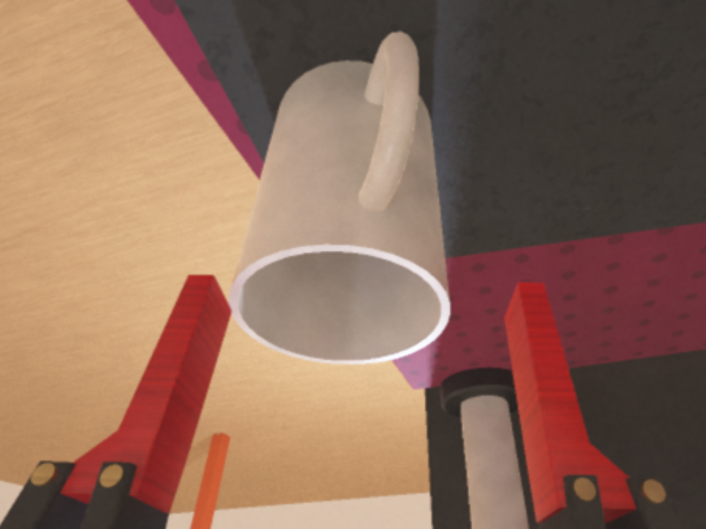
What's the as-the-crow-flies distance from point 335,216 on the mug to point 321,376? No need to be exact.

About 213 centimeters

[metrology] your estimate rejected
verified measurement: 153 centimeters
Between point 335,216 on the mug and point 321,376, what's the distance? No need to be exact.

153 centimeters

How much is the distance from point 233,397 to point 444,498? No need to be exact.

About 152 centimeters

